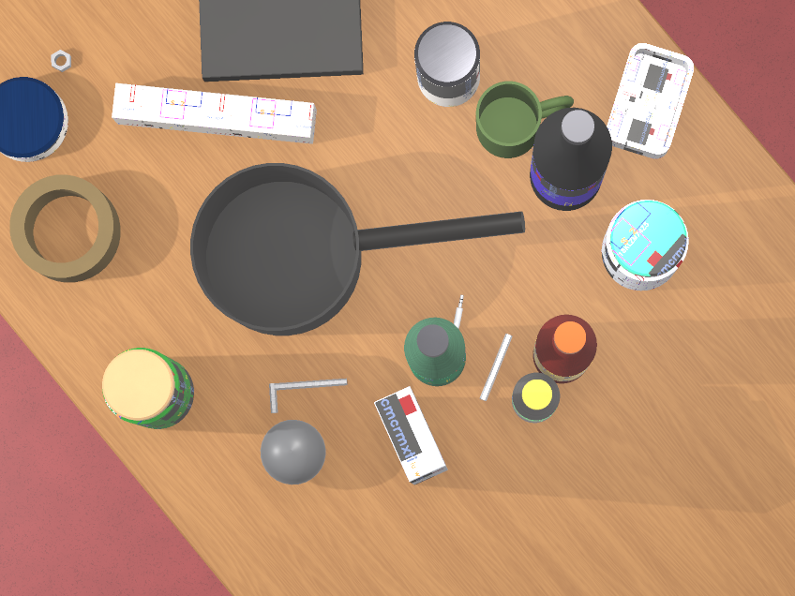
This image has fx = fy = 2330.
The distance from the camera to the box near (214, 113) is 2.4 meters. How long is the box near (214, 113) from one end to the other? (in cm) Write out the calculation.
Depth = 240.0 cm (from the question)
Edges: (114, 103), (314, 123)
Size in pixels = √((314 - 114)² + (123 - 103)²) = 201 px
True size = depth × size in pixels / focal length = 240.0 × 201 / 2330 = 20.7 cm
